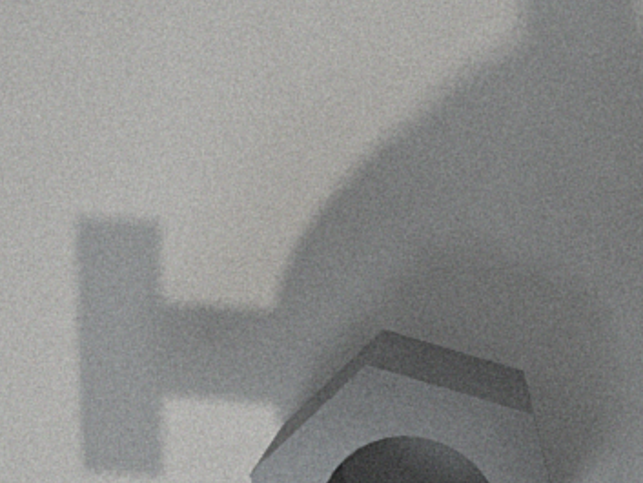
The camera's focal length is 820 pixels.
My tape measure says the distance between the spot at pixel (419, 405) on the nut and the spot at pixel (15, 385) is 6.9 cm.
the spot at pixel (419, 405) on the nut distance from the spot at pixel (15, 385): 6.9 cm
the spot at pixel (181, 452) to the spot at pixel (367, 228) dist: 4.6 cm
